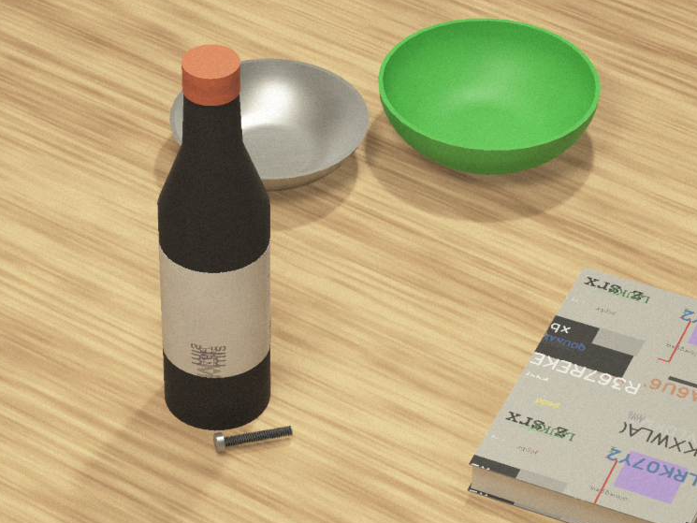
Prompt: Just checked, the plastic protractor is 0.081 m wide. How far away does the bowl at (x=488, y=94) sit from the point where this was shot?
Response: 1.72 m

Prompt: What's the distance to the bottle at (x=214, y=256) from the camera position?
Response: 1.41 m

